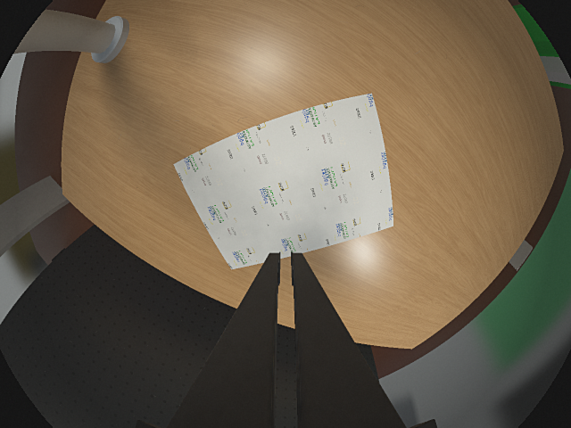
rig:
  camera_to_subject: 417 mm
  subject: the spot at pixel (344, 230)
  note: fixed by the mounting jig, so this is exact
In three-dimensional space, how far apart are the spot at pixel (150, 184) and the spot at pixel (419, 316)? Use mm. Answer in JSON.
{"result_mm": 1030}
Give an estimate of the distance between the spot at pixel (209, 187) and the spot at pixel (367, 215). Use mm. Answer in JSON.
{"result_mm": 337}
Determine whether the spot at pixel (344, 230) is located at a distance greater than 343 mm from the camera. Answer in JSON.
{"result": true}
